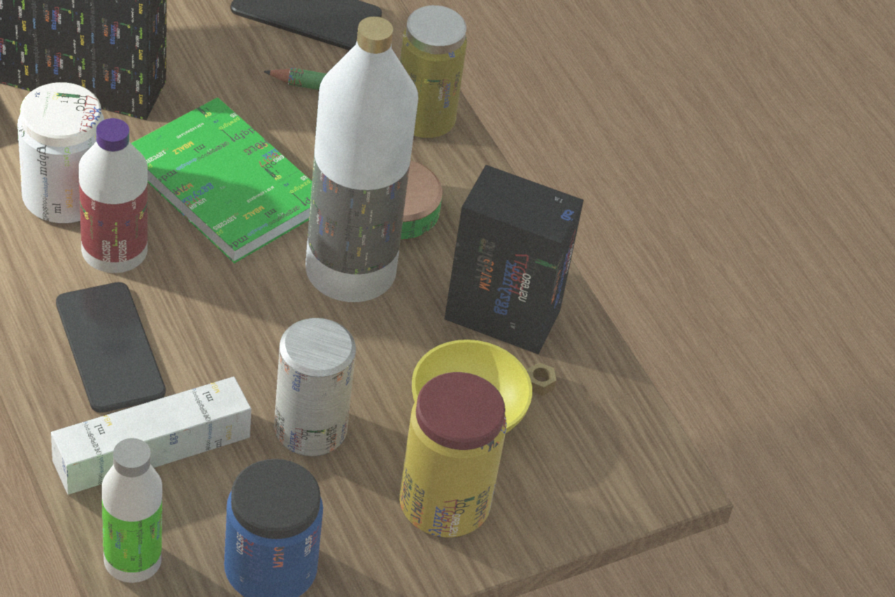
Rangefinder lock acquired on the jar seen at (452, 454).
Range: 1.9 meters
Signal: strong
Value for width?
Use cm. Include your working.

Distance = 190.0 cm (your figure)
Endpoints: (406, 447), (499, 461)
Size in pixels = sqrt((499 - 406)^2 + (461 - 447)^2) = 94 px
Focal length: about 2240 px
Real size = distance * size in pixels / focal length = 190.0 * 94 / 2240 = 8.0 cm
